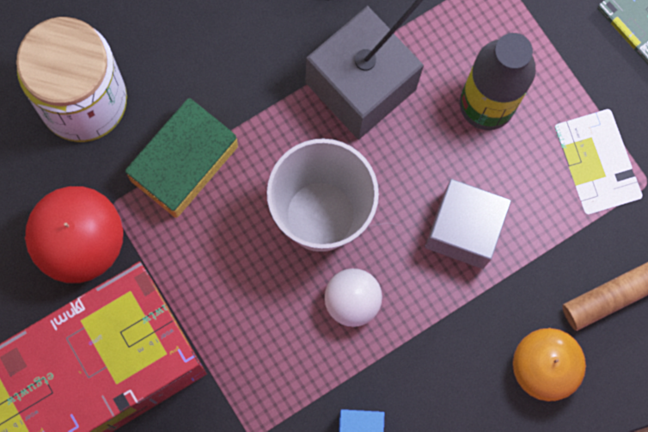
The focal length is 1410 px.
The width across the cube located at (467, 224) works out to 56 millimeters.
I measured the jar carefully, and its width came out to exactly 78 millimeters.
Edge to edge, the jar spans 78 millimeters.
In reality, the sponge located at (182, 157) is 62 millimeters wide.
